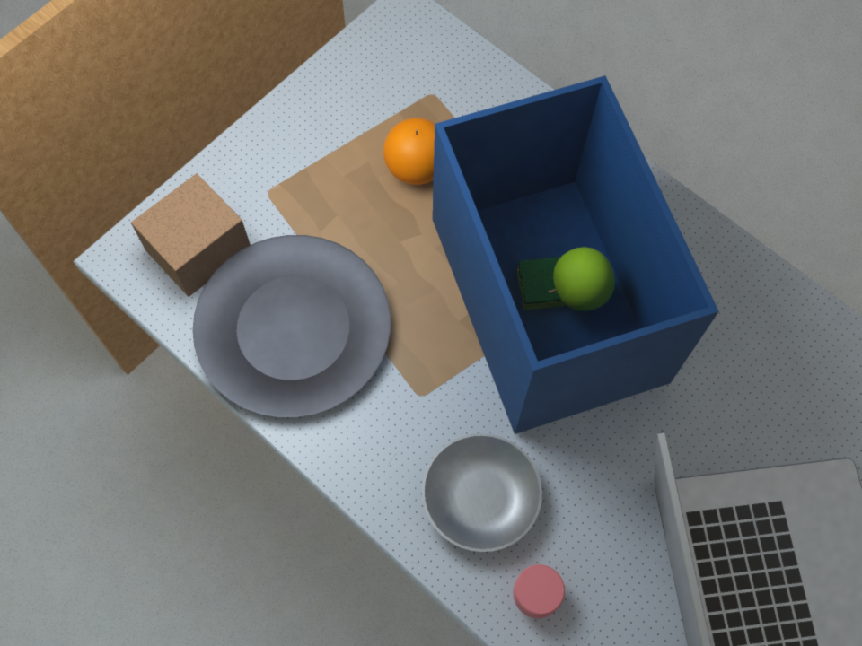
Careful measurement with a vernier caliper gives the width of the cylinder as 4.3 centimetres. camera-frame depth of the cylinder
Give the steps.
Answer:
True size = 4.3 cm (your figure)
Edges: (519, 610), (557, 572)
Size in the image = sqrt((557 - 519)^2 + (610 - 572)^2) = 54 px
Focal length: about 1050 px
Distance = focal length * true size / size in the image = 1050 * 4.3 / 54 = 83.6 cm
